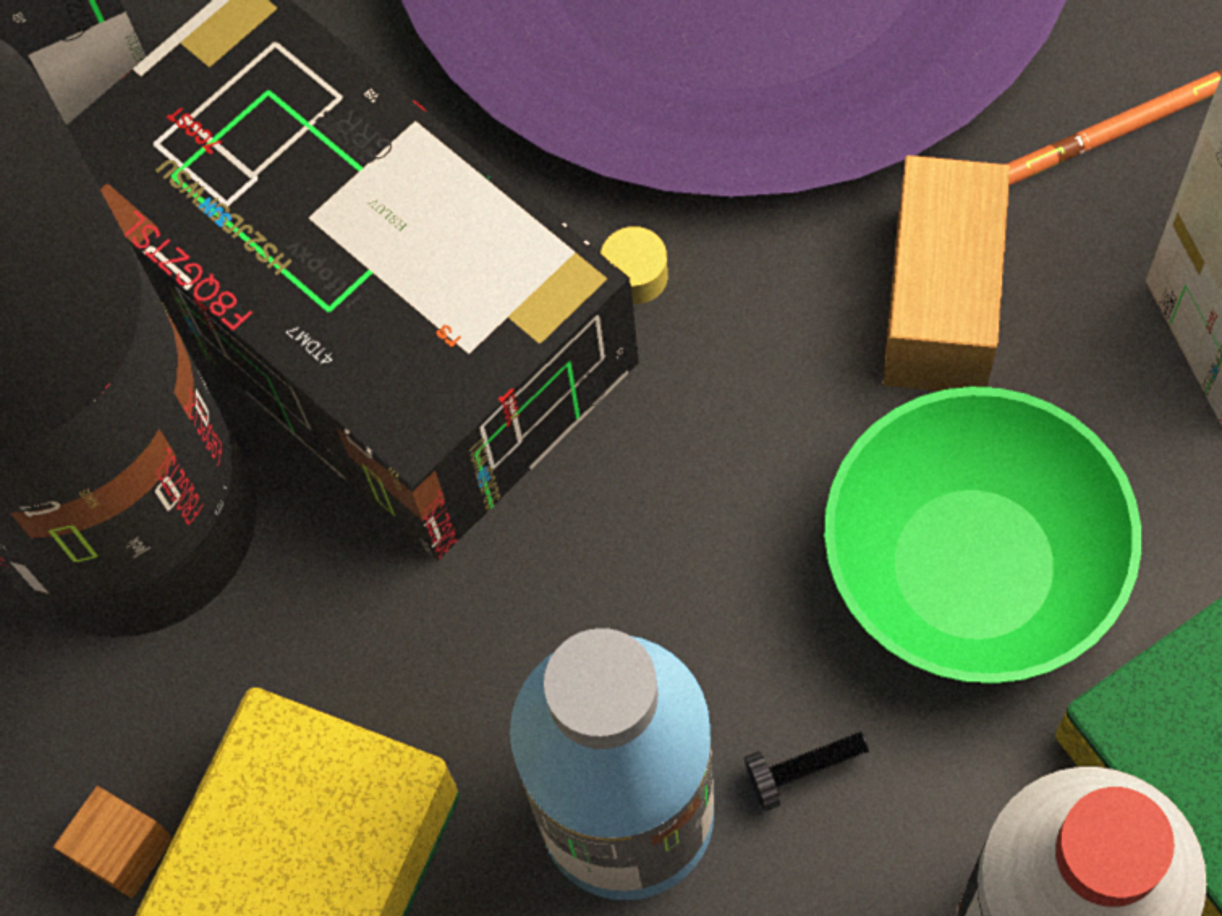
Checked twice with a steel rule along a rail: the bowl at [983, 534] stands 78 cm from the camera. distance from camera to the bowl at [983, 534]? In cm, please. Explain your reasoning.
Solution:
Distance = 78.0 cm (from the question)
So the depth is 78.0 cm.
